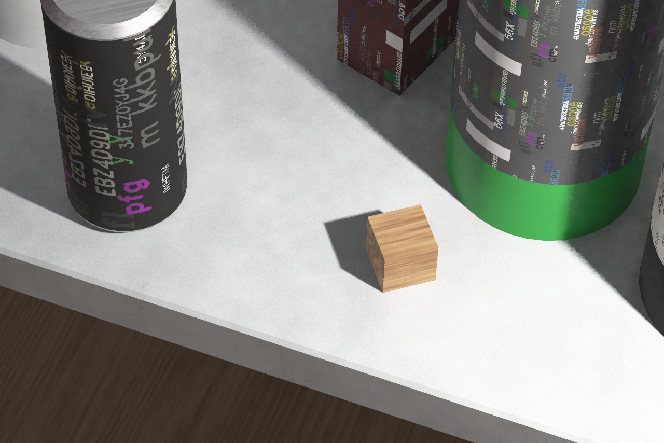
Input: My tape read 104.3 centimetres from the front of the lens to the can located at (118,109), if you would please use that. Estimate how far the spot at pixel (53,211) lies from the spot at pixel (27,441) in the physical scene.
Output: It comes to 83.7 centimetres.
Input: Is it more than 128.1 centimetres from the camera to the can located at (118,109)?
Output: nope
